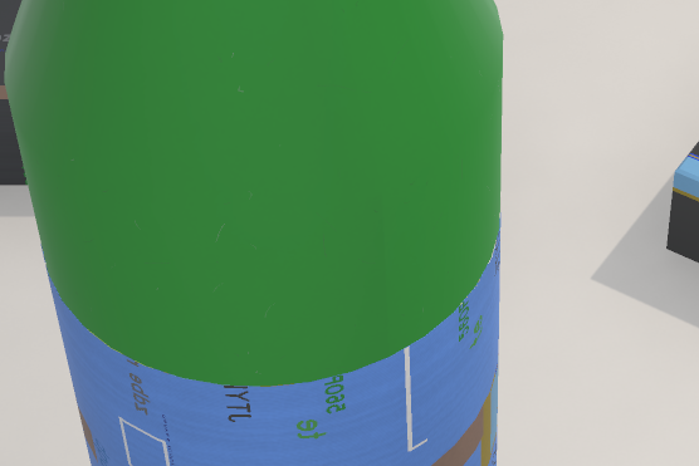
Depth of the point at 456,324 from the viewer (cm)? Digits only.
31.8

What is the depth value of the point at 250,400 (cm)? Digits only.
30.8

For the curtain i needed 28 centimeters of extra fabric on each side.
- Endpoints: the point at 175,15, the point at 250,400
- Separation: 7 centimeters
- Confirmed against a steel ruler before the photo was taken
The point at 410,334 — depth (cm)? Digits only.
31.8

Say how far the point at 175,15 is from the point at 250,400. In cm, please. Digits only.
7

